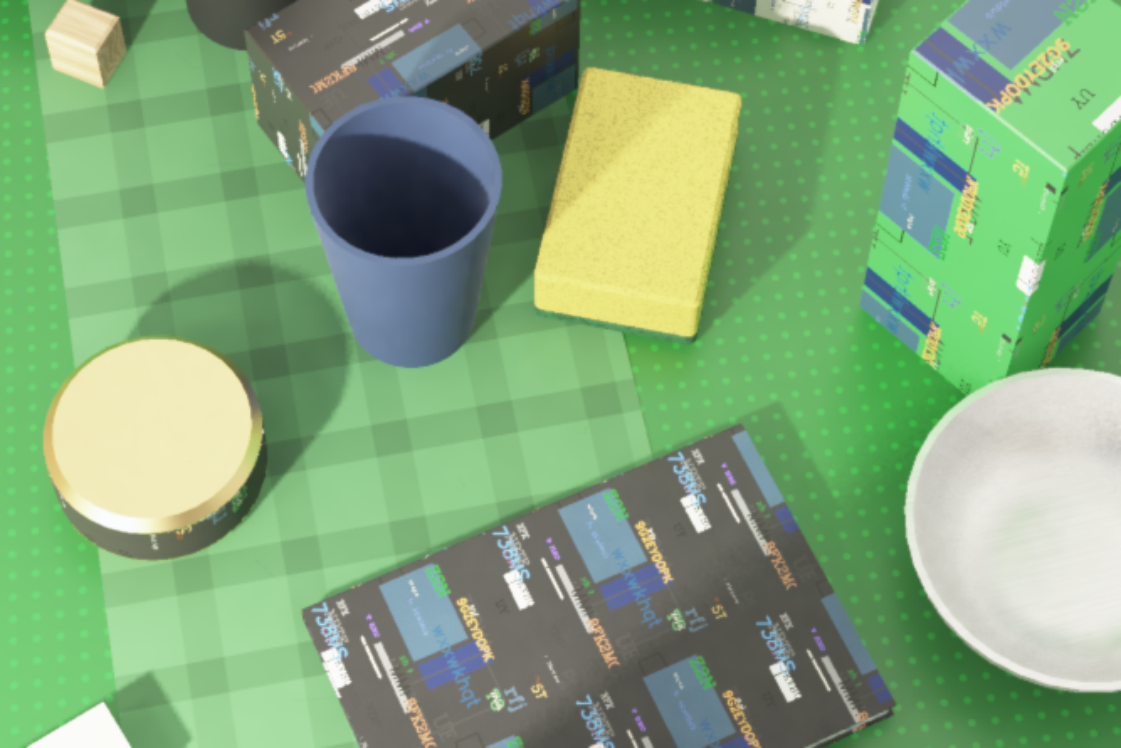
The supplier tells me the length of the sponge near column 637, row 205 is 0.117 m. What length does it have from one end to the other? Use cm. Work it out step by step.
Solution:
Actual span = 11.7 cm (given)
So the length is 11.7 cm.
